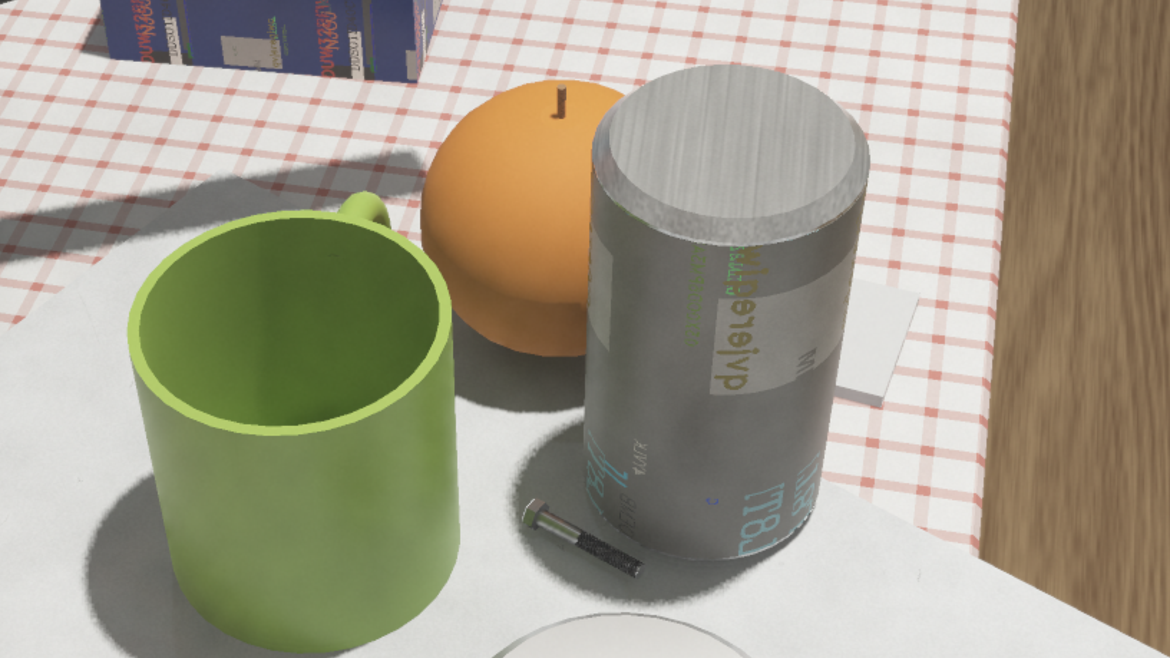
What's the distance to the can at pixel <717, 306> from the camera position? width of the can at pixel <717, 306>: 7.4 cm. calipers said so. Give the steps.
Physical span: about 7.4 cm (given)
Edge pixels: (588, 308), (846, 316)
Apparent span = sqrt((846 - 588)^2 + (316 - 308)^2) = 258 px
Focal length: about 2020 px
Distance = focal length * physical span / apparent span = 2020 * 7.4 / 258 = 57.9 cm
